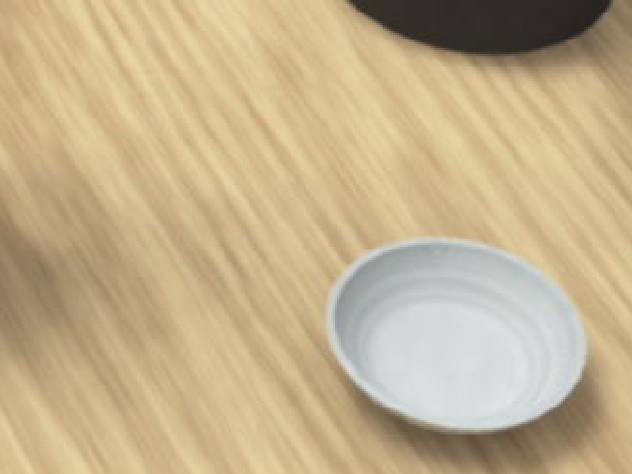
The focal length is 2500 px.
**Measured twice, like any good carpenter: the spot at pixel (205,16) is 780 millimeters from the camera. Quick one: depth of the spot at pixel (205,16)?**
The distance from the camera to the spot at pixel (205,16) is 780 millimeters.

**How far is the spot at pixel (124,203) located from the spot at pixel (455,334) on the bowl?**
The segment joining the spot at pixel (455,334) on the bowl and the spot at pixel (124,203) has a length of 103 millimeters.

